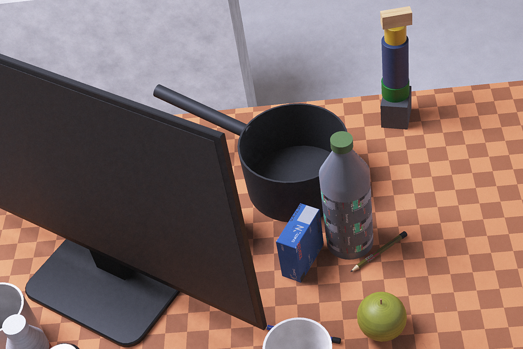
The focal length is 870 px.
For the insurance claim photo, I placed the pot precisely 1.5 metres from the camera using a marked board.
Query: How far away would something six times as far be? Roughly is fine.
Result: 9 metres
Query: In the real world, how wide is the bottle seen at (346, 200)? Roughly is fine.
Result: ~0.07 metres
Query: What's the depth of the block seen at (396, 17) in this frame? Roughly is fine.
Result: ~1.36 metres
